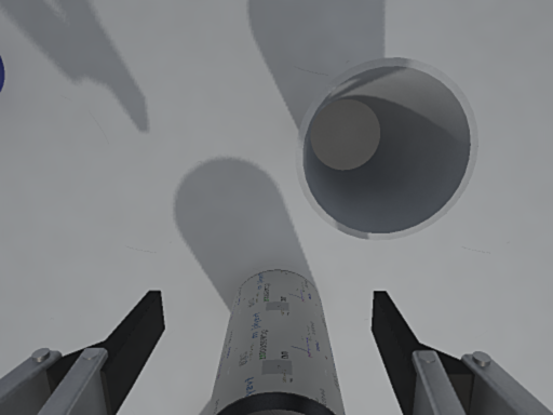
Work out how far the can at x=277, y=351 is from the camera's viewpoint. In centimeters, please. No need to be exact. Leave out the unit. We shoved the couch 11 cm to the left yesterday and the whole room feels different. 17
